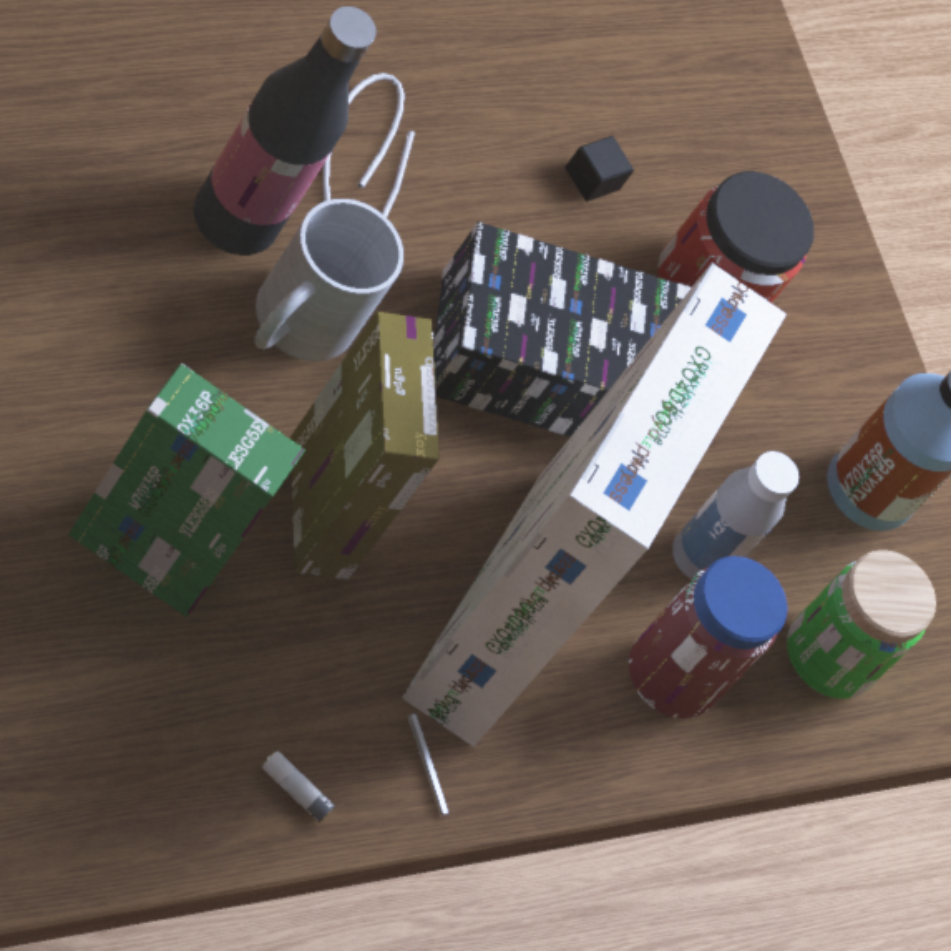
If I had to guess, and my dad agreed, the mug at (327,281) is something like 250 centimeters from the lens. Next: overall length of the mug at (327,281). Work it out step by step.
Depth ≈ 276.9 cm
Edges: (282, 350), (376, 209)
Apparent size = √((376 - 282)² + (350 - 209)²) = 169 px
Focal length ≈ 4260 px
Real size = depth × apparent size / focal length = 276.9 × 169 / 4260 = 11.0 cm
